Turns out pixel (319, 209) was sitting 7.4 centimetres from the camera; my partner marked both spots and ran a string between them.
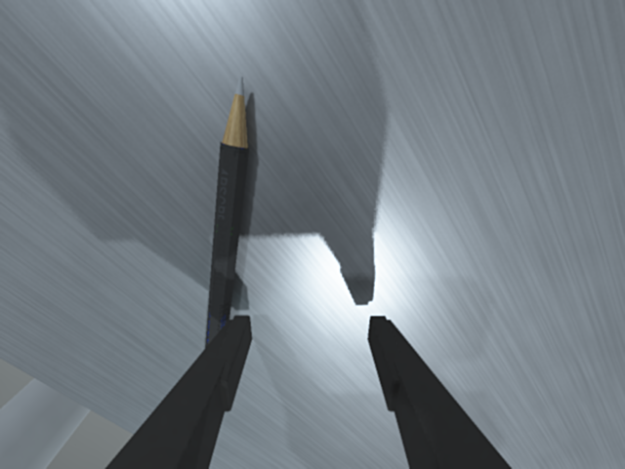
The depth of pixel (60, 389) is 9.7 centimetres.
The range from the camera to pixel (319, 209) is 7.4 centimetres.
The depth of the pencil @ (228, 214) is 6.6 centimetres.
